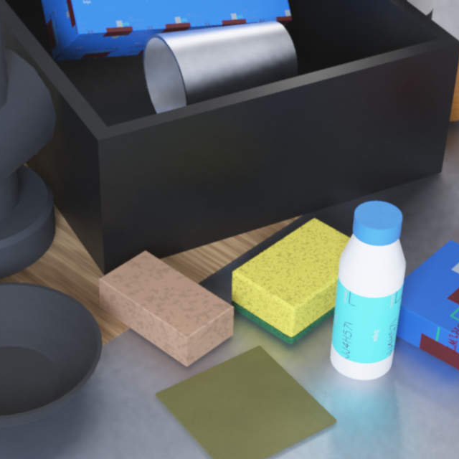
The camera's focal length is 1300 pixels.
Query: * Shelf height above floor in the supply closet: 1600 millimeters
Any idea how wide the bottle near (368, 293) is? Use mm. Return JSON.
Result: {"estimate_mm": 41}
